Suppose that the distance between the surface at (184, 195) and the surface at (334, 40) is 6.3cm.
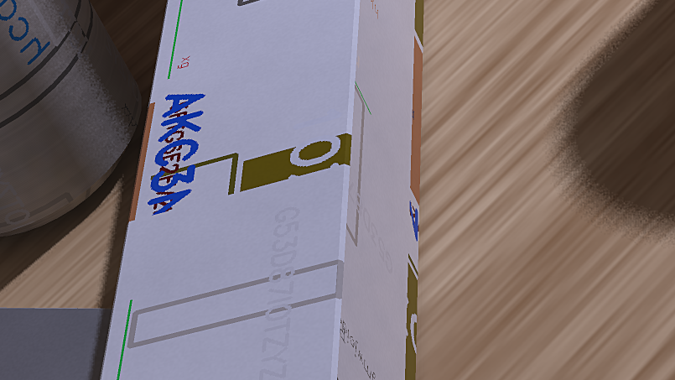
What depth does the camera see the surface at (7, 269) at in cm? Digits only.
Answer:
62.8
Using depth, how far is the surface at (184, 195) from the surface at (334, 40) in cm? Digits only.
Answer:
6.3
